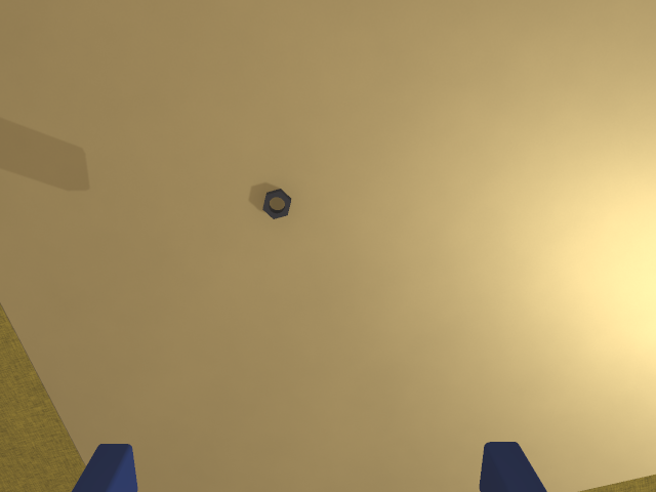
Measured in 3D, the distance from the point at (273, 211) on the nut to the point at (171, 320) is 85 mm.
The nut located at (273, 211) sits 247 mm from the camera.
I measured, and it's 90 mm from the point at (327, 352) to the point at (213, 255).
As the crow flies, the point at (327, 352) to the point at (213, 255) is 90 mm.
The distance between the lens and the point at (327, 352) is 300 mm.
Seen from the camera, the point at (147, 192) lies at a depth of 264 mm.
